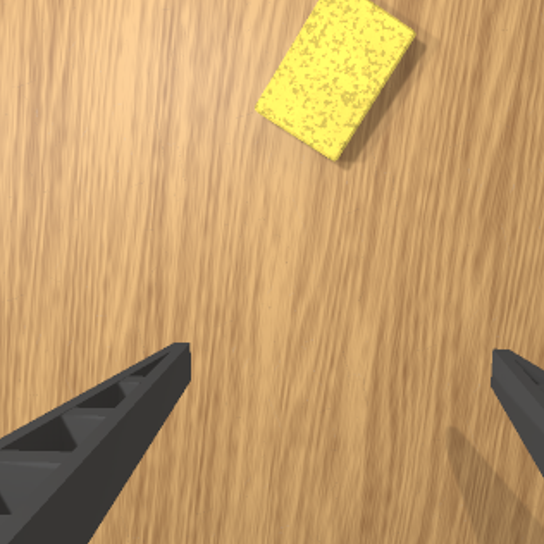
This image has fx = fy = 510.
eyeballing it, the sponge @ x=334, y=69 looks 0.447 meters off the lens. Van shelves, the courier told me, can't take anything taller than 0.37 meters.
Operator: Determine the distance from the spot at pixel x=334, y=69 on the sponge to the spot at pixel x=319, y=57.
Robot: about 0.013 meters
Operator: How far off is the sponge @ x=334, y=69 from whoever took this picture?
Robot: about 0.34 meters
